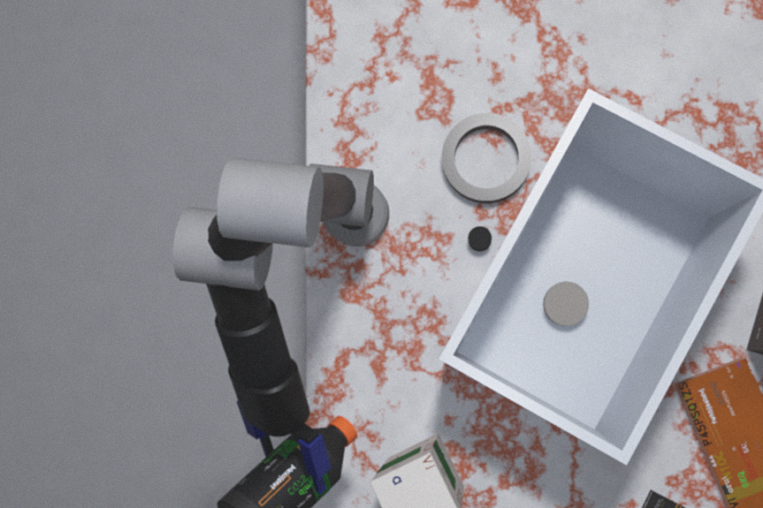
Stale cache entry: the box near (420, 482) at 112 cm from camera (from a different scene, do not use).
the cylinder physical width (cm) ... 5
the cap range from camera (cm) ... 113
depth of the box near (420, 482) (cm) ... 94
